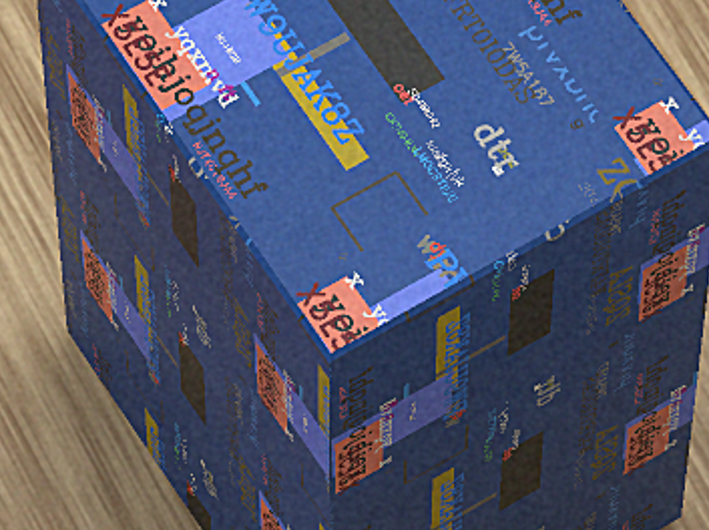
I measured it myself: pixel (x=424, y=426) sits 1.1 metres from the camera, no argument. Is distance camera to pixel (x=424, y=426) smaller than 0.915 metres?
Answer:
No.
